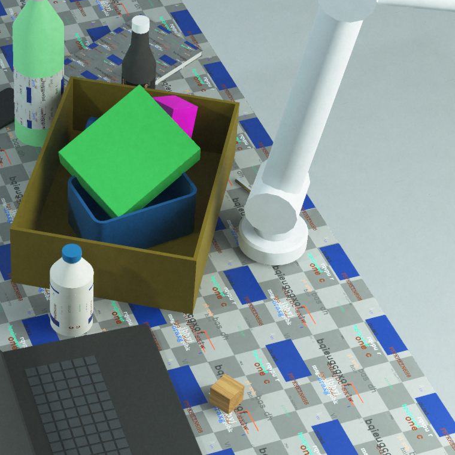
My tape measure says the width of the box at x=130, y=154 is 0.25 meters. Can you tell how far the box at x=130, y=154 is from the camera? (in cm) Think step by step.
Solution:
Actual span ≈ 25.0 cm, as given
Edge pixels: (87, 191), (171, 119)
Span in the image = √((171 - 87)² + (191 - 119)²) = 111 px
Focal length ≈ 1710 px
Depth = focal length × actual span / span in the image = 1710 × 25.0 / 111 = 385.1 cm
